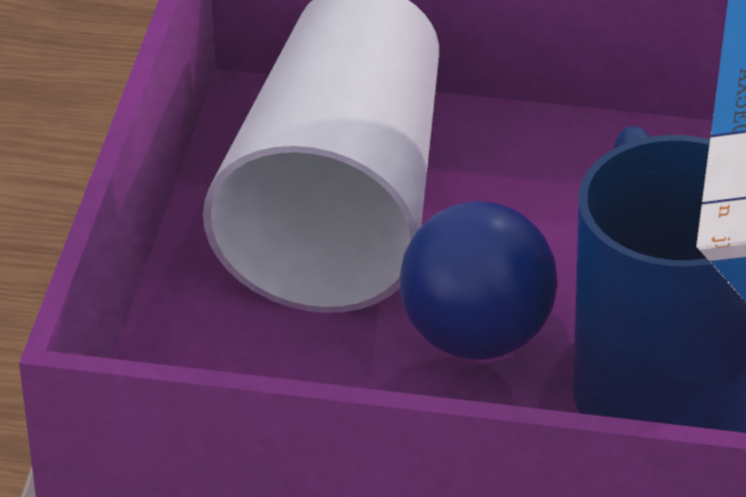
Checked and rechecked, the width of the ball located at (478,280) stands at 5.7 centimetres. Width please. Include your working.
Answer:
Real span = 5.7 cm (given)
So the width is 5.7 cm.
